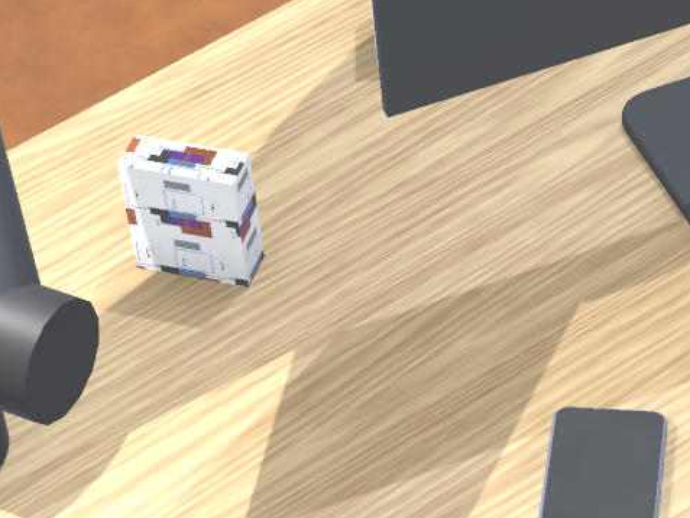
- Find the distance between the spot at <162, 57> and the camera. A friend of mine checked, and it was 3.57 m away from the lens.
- 3.57 m
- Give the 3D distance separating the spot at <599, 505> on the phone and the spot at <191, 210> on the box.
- 0.35 m
